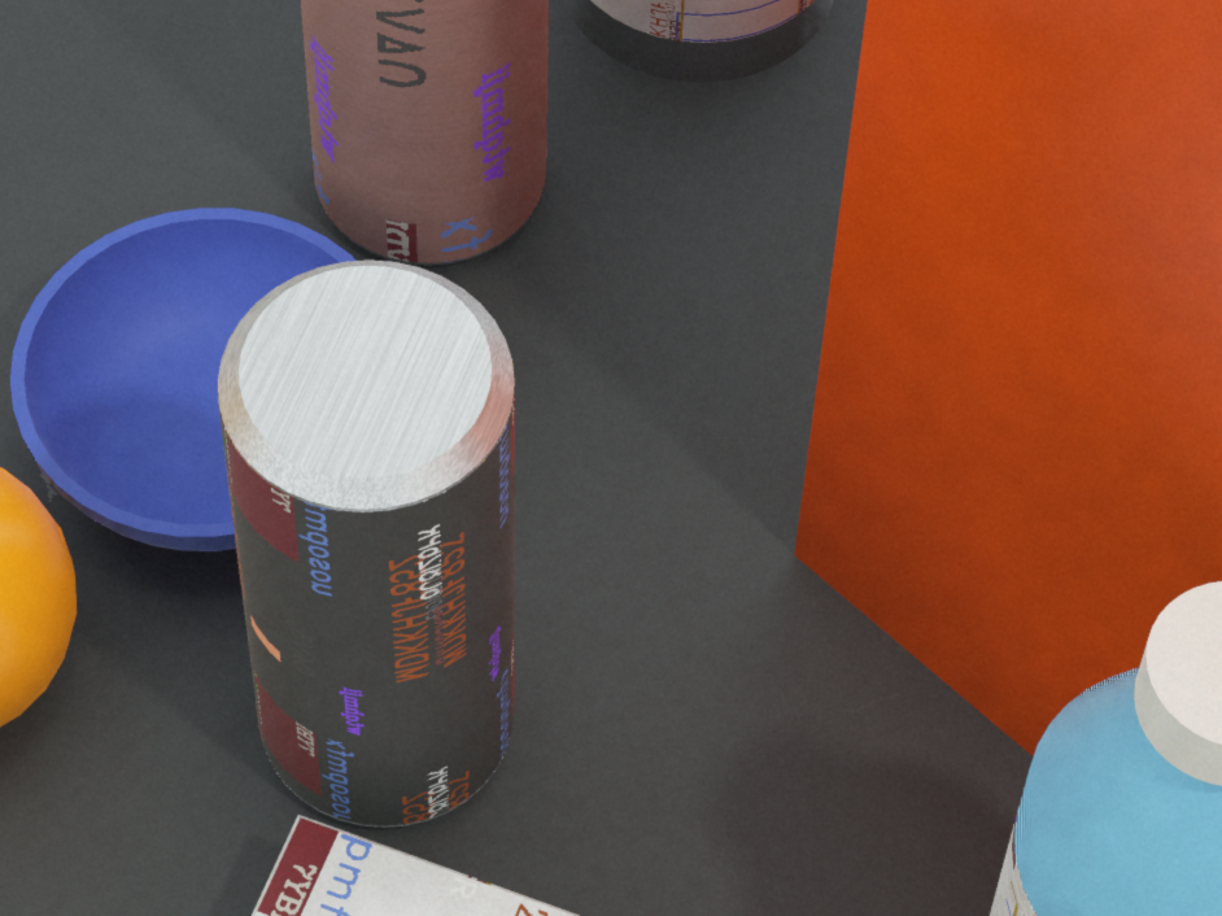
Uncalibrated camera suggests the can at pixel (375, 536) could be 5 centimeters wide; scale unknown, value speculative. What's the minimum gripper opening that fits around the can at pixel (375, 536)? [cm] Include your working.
Distance from the camera ~ 66.6 cm
Edges: (236, 543), (514, 543)
Span in pixels = 514 - 236 = 278 px
Focal length ~ 3600 px
Actual span = distance from the camera * span in pixels / focal length = 66.6 * 278 / 3600 = 5.1 cm
